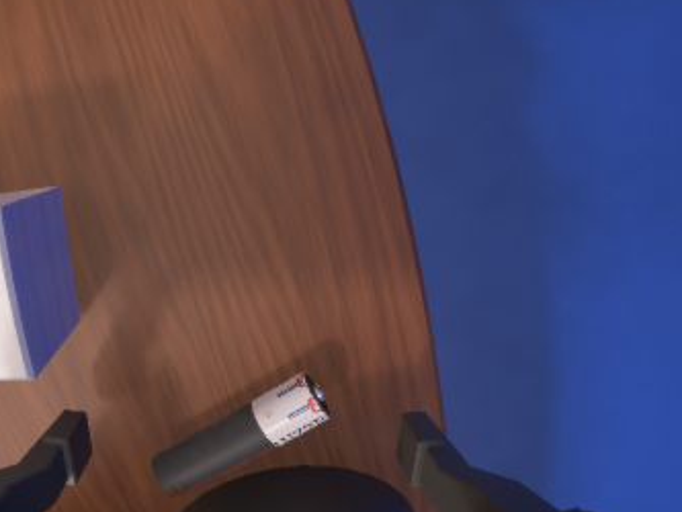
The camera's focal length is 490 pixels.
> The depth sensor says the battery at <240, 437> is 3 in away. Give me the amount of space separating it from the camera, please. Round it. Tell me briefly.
3 in.
